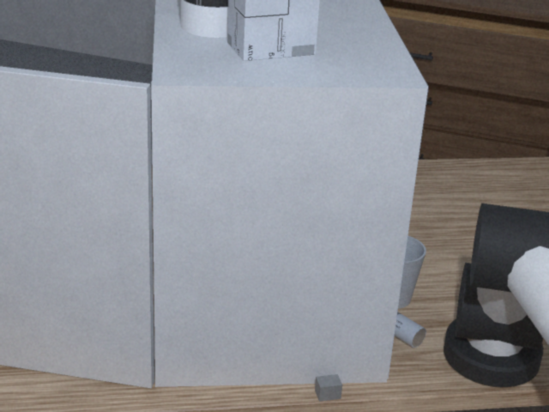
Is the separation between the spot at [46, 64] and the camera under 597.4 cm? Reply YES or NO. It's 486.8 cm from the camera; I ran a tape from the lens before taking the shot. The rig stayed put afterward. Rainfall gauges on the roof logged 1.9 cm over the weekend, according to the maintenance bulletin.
YES

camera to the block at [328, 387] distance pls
154.5 cm

